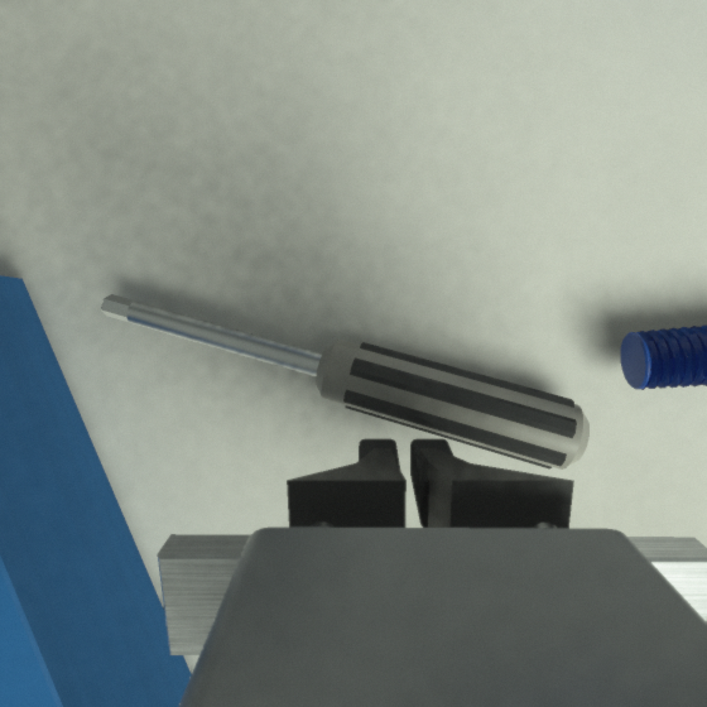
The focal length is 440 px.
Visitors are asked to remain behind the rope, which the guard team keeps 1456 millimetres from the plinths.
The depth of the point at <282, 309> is 146 millimetres.
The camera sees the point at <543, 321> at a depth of 132 millimetres.
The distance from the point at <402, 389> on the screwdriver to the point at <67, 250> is 131 millimetres.
